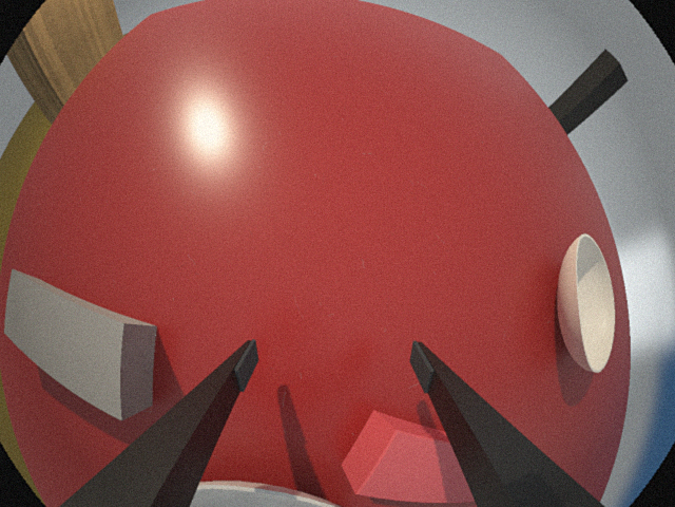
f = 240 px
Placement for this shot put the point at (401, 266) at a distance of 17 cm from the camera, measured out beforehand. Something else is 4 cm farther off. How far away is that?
21 cm
